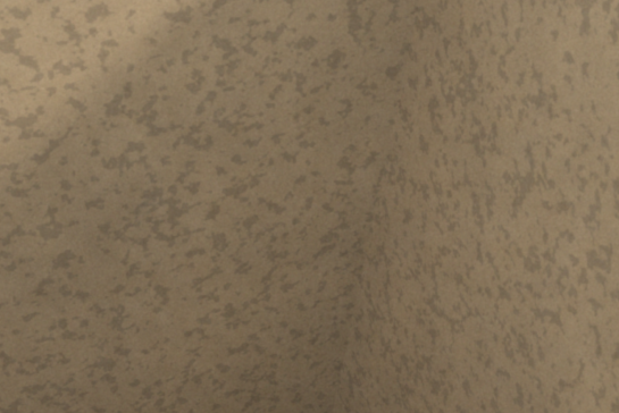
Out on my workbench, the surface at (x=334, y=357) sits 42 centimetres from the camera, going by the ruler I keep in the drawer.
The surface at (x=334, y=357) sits 42 centimetres from the camera.
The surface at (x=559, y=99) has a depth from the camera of 28.1 centimetres.
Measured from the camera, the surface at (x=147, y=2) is 30.1 centimetres away.
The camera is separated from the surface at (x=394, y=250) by 37.3 centimetres.
